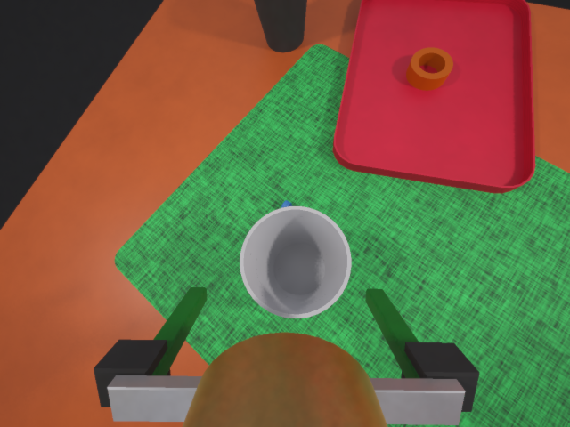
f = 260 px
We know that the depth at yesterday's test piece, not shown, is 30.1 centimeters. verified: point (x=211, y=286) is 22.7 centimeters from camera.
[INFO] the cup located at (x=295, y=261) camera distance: 22.3 centimeters
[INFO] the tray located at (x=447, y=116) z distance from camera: 25 centimeters
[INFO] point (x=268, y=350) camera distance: 6 centimeters
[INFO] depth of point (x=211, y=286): 22.7 centimeters
